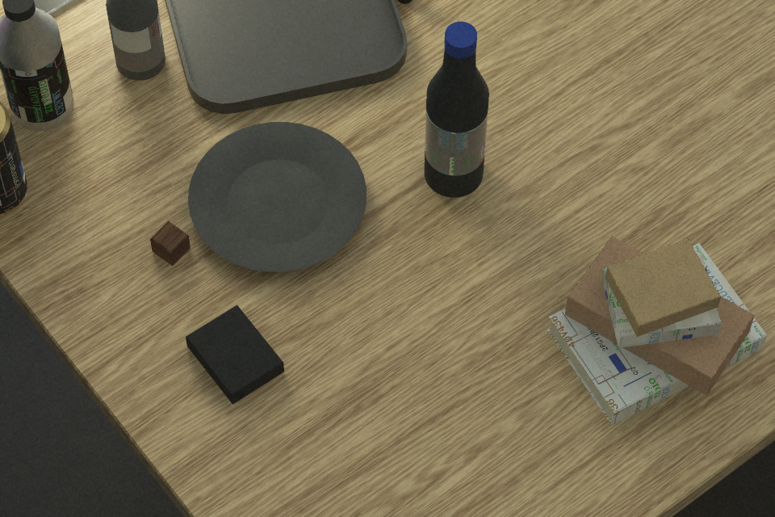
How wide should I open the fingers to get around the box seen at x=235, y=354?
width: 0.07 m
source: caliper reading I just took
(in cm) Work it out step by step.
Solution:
True size ≈ 7.0 cm (as stated)
So the width is 7.0 cm.
